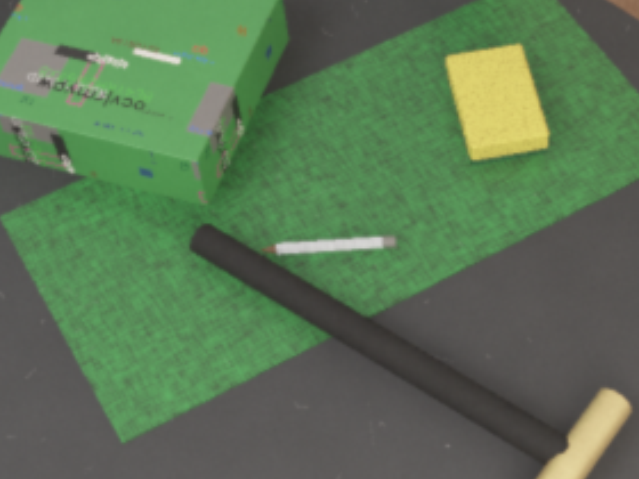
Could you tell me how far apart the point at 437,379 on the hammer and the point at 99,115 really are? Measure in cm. Around 33 centimeters
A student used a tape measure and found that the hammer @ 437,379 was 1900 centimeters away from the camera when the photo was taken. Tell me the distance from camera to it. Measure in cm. That 1900 centimeters doesn't fit this picture. I'd estimate 101.7 centimeters.
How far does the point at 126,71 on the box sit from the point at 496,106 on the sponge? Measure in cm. Around 28.5 centimeters
